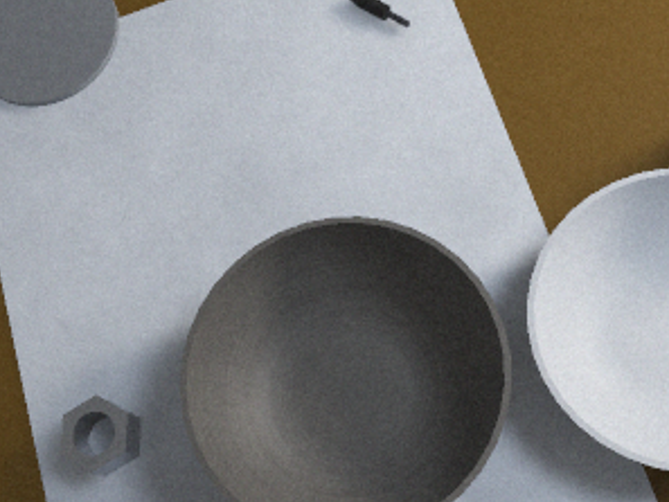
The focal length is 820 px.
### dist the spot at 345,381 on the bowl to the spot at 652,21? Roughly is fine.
9 inches.

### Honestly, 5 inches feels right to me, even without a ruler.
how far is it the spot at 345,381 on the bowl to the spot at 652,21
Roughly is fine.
9 inches.

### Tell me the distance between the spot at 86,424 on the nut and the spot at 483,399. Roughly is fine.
7 inches.

